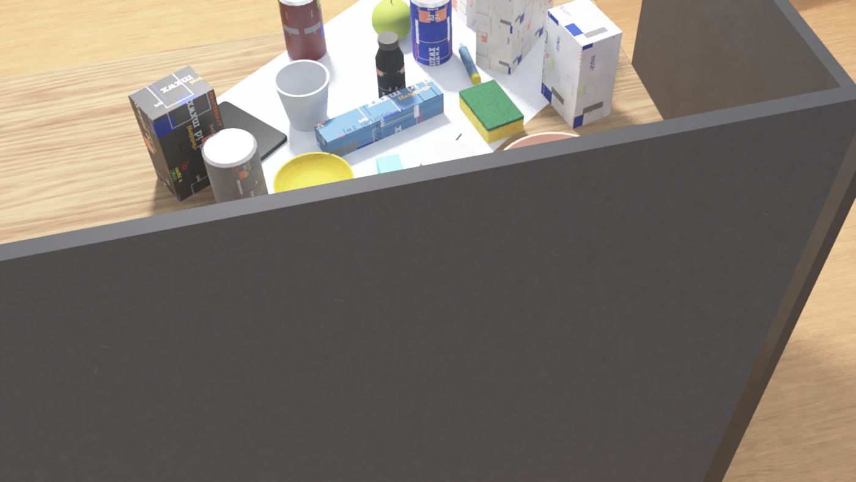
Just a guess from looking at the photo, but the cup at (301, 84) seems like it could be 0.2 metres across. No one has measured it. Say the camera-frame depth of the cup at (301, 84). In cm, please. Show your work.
Actual size: about 7.2 cm
Edges: (278, 94), (327, 97)
Size in pixels = sqrt((327 - 278)^2 + (97 - 94)^2) = 49 px
Focal length: about 940 px
Distance = focal length * actual size / size in pixels = 940 * 7.2 / 49 = 138.1 cm
